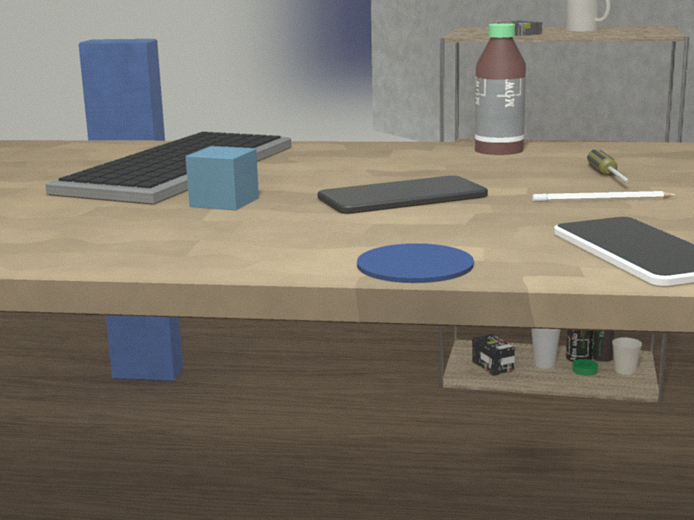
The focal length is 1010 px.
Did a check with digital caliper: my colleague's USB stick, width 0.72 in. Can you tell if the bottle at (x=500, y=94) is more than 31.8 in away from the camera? yes
